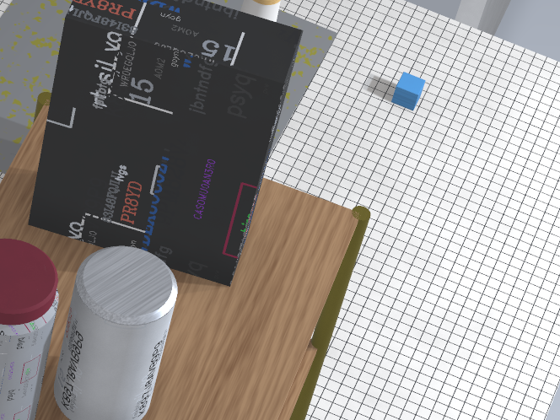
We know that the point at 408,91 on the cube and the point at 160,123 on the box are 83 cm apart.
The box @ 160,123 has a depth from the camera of 203 cm.
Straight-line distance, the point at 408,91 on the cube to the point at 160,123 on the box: 83 cm.
